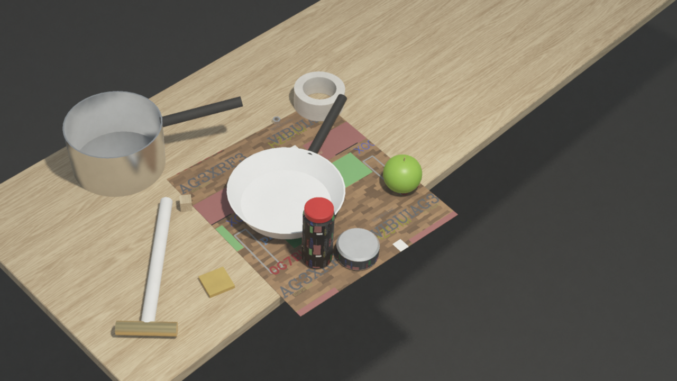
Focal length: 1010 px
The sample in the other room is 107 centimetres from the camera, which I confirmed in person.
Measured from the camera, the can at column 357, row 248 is 195 centimetres away.
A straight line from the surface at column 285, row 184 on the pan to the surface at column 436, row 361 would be 85 centimetres long.
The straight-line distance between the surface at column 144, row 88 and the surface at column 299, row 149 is 144 centimetres.
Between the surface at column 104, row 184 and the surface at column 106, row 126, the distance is 19 centimetres.
